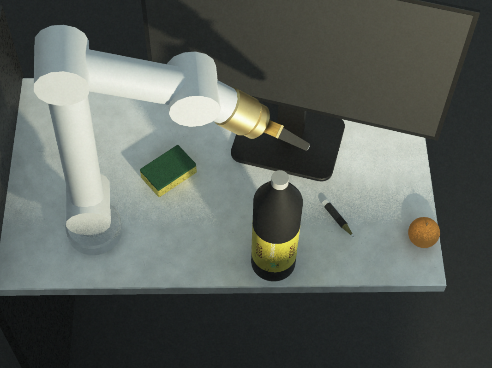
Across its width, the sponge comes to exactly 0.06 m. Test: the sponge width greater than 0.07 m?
Nope.
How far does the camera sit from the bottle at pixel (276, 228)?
The camera is 1.39 m from the bottle at pixel (276, 228).
